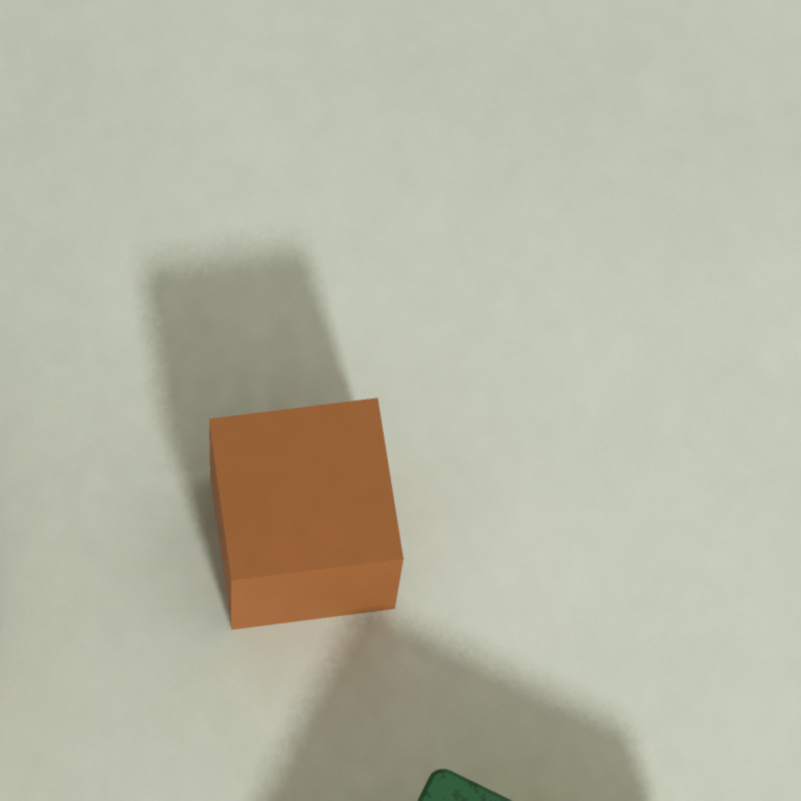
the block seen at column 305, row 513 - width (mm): 37
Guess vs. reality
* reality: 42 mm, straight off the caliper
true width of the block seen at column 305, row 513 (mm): 42
